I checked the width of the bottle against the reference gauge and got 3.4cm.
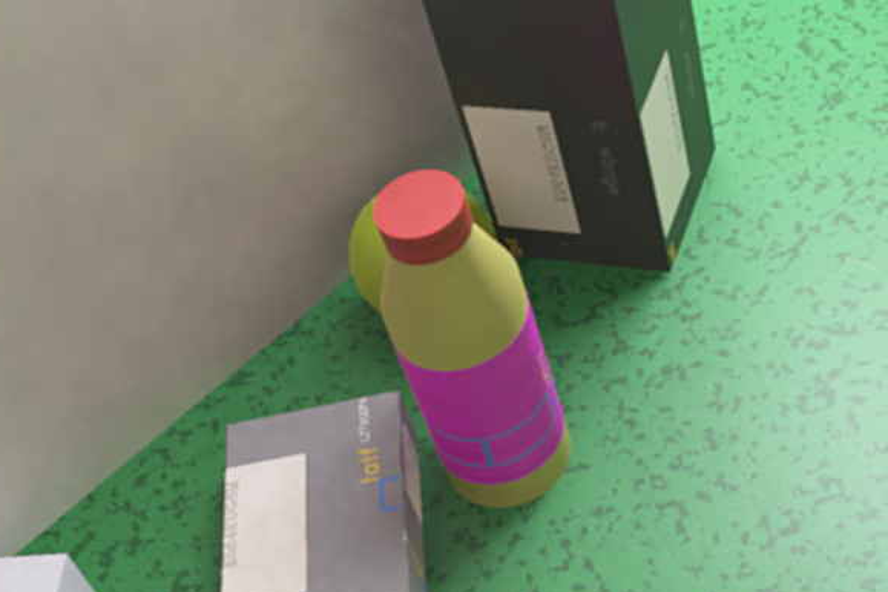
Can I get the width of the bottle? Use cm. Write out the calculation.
Physical size: about 3.4 cm (as stated)
No estimate is needed, so the answer is 3.4 cm.
